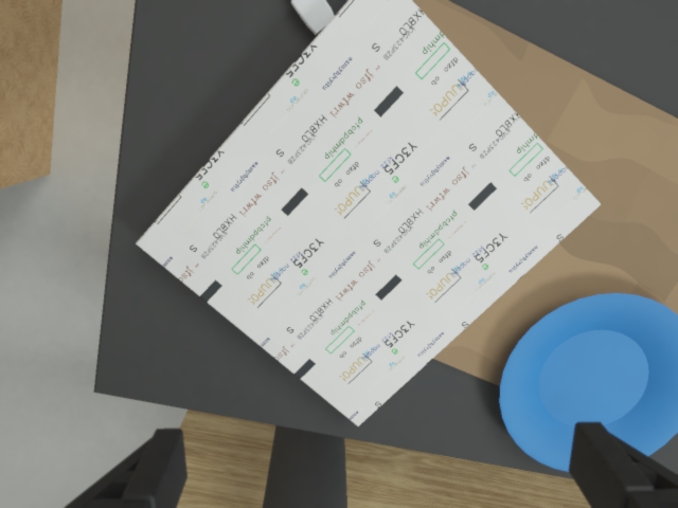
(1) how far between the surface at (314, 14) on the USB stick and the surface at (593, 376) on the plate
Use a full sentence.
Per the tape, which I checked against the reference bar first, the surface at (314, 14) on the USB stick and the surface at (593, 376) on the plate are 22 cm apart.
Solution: A string stretched from the surface at (314, 14) on the USB stick to the surface at (593, 376) on the plate would measure 22 cm.
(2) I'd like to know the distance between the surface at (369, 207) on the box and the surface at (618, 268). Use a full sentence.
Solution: The vector from the surface at (369, 207) on the box to the surface at (618, 268) has a length of 12.8 cm.
